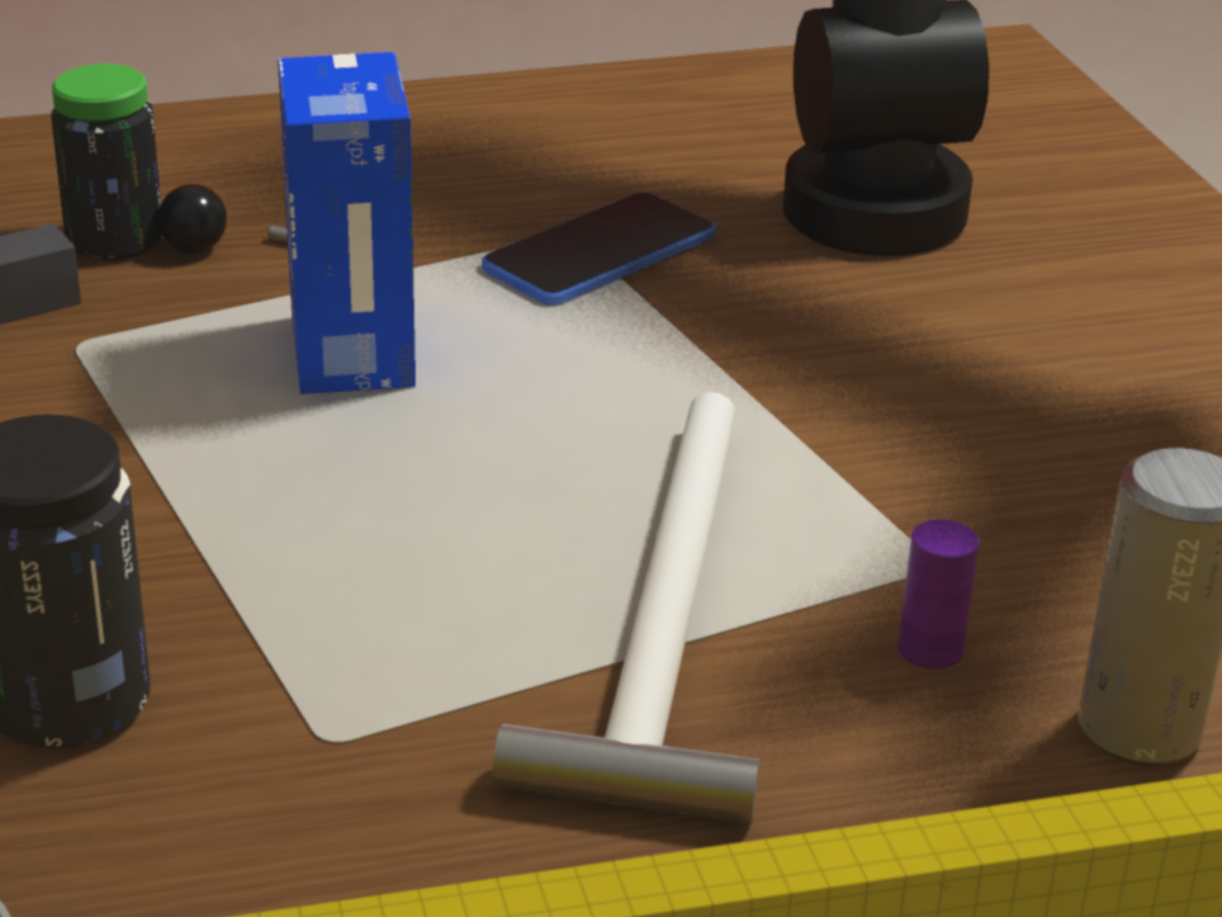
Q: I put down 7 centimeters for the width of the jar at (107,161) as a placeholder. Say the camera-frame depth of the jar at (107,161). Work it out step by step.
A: Real size ≈ 6.0 cm
Opposite edges: (58, 166), (156, 157)
Size in the image = √((156 − 58)² + (166 − 157)²) = 98 px
Focal length ≈ 2230 px
Depth = focal length × real size ÷ size in the image = 2230 × 6.0 ÷ 98 = 136.5 cm
